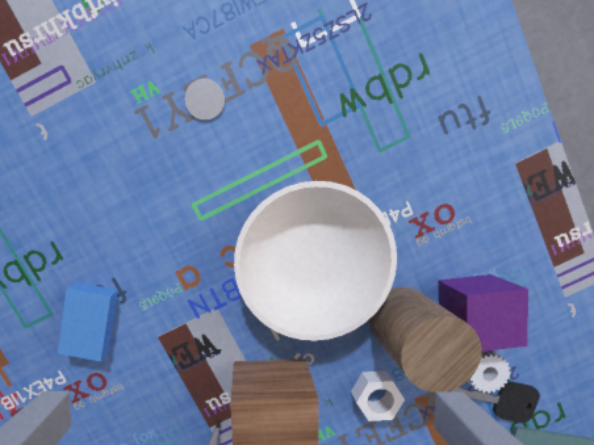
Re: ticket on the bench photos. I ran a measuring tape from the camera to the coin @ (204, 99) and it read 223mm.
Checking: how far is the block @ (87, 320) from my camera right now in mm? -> About 216mm
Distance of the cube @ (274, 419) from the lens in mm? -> About 202mm
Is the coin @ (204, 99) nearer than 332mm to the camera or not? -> Yes
